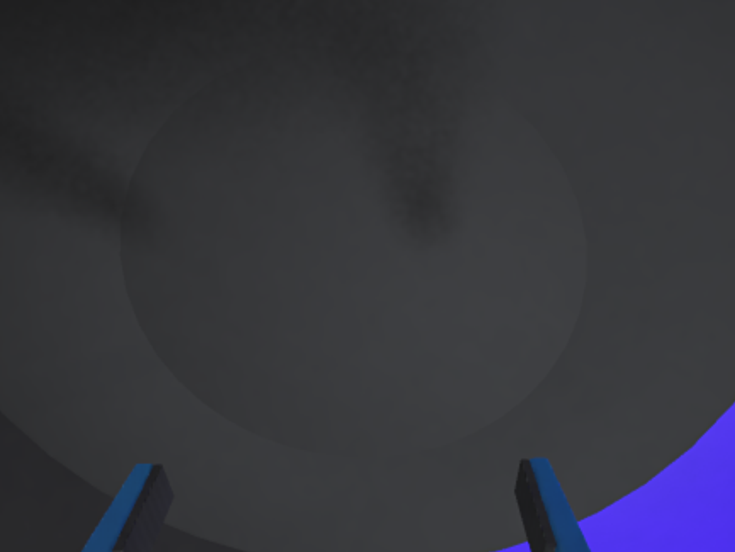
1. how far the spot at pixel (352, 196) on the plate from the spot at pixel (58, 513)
approx. 15.8 in
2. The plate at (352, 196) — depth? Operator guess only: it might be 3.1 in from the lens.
approx. 5.9 in
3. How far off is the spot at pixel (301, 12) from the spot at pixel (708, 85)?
approx. 4 in
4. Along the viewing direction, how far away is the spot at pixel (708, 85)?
approx. 4.7 in
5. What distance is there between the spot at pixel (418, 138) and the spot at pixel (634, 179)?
approx. 2.4 in
